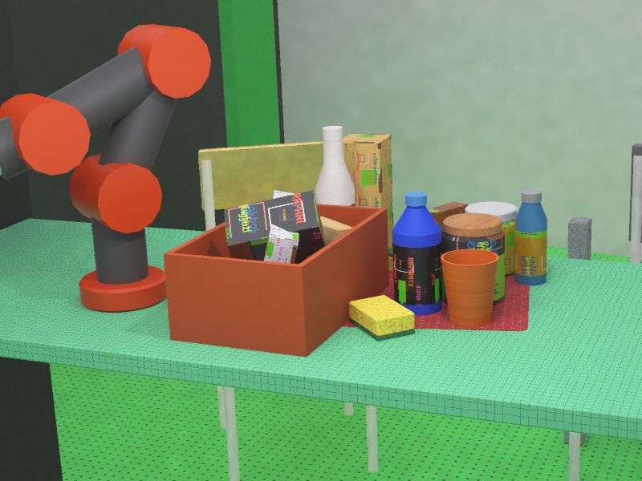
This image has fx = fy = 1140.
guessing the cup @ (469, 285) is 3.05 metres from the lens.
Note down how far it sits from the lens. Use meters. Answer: 1.5 metres
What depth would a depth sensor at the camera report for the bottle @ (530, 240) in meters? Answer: 1.66 metres
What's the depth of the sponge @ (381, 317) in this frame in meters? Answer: 1.48 metres
